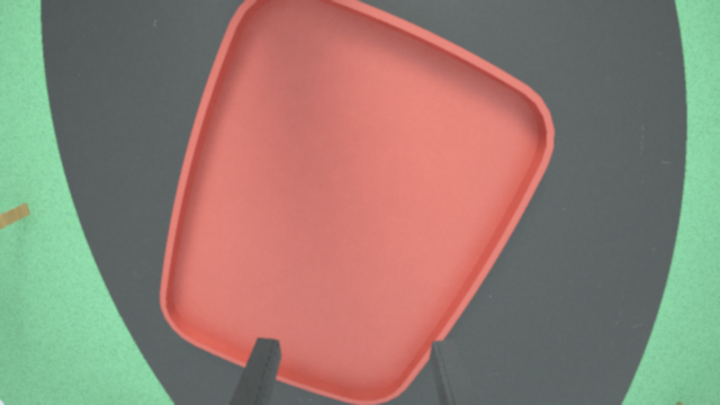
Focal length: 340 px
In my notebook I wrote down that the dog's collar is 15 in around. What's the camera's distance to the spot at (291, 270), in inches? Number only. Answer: 9
